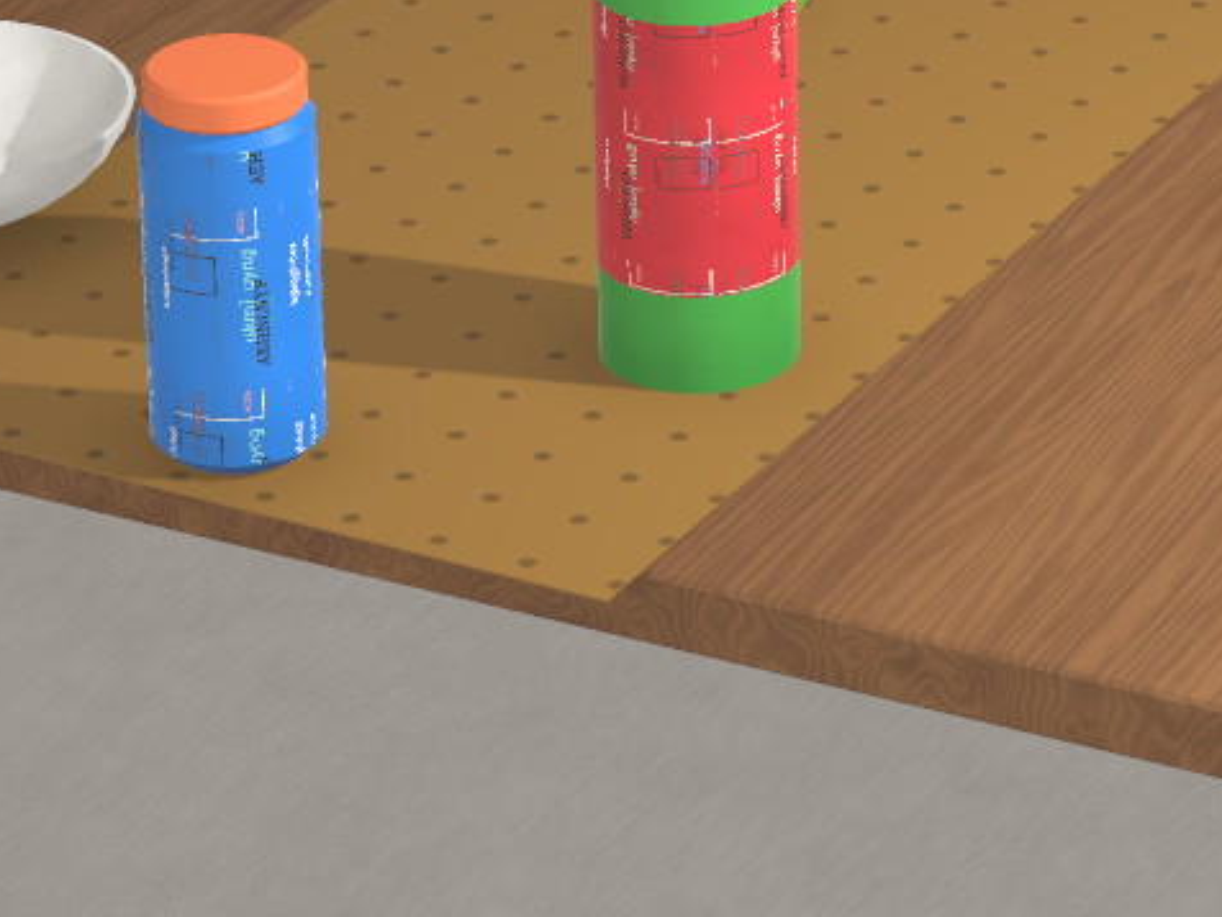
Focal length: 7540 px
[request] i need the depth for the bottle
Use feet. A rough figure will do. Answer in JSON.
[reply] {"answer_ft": 9}
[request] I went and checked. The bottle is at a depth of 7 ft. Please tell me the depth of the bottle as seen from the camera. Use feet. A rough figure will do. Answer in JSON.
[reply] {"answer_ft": 7}
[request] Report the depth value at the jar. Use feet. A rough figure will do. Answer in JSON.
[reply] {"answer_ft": 7}
